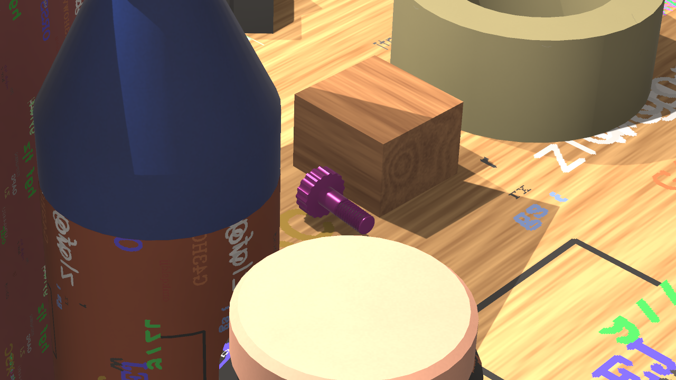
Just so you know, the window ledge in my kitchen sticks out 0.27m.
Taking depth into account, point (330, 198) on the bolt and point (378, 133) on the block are 0.03m apart.
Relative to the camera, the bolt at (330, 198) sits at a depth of 0.64m.
